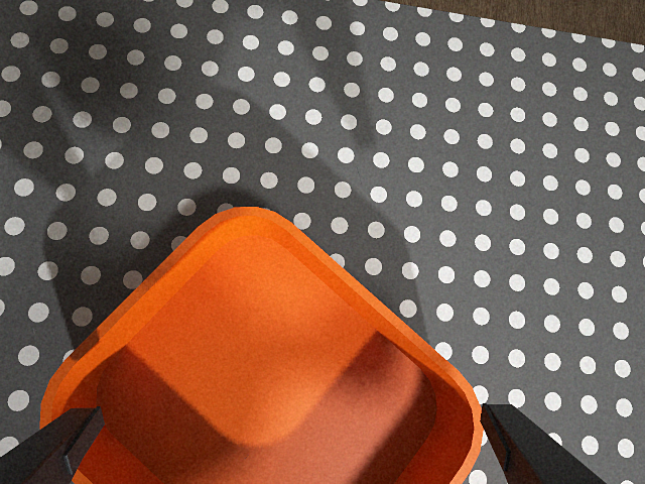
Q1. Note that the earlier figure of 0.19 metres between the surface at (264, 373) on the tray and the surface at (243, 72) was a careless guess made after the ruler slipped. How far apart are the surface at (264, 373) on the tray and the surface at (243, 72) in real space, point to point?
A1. 0.13 metres

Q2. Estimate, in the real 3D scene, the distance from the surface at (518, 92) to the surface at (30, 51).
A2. 0.22 metres

